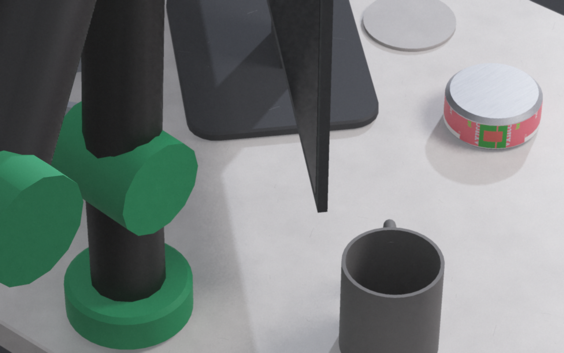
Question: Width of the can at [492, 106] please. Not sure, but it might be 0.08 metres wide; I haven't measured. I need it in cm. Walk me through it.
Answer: Depth: about 190.0 cm
Edge pixels: (444, 103), (541, 109)
Size in pixels = sqrt((541 - 444)^2 + (109 - 103)^2) = 97 px
Focal length: about 2200 px
Actual size = depth * size in pixels / focal length = 190.0 * 97 / 2200 = 8.4 cm
